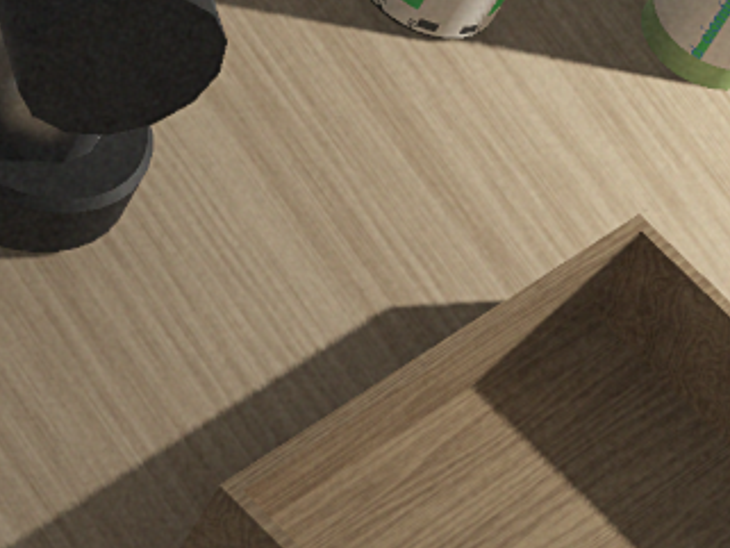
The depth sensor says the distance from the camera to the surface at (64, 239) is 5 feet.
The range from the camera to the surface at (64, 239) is 5 feet.
